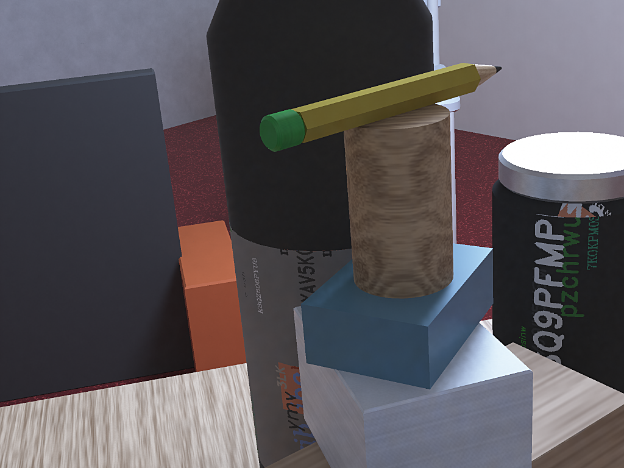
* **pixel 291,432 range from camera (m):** 0.371
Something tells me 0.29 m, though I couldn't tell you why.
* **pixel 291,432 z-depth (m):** 0.371
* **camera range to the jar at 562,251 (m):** 0.431
